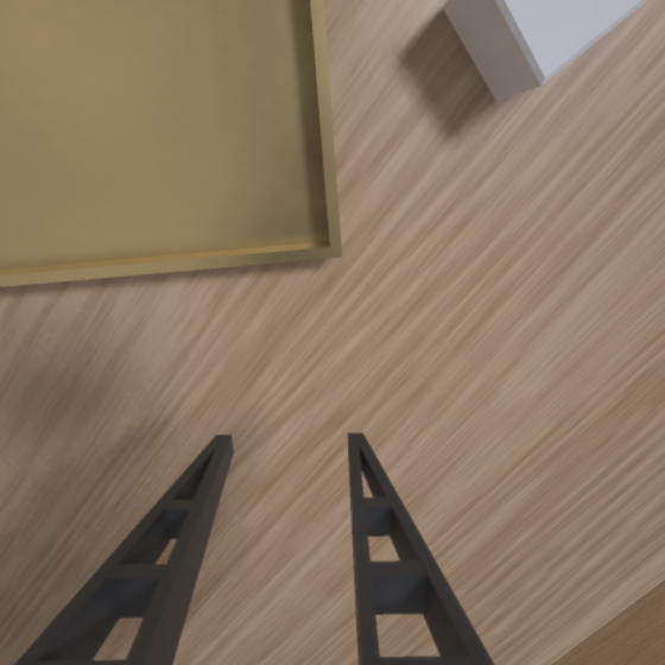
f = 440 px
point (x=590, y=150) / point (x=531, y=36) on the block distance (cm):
5
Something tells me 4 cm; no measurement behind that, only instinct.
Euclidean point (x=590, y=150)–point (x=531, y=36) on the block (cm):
5
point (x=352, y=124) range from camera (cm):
13
